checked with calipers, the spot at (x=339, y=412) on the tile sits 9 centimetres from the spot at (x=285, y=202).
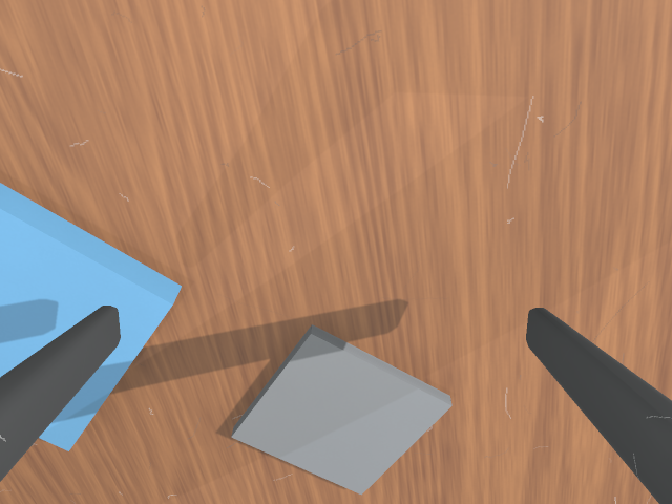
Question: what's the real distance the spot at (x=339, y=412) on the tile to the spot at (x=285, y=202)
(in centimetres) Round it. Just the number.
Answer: 9

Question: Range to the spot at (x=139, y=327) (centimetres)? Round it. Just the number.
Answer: 20

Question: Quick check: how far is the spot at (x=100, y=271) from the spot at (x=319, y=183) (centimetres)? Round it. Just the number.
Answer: 8

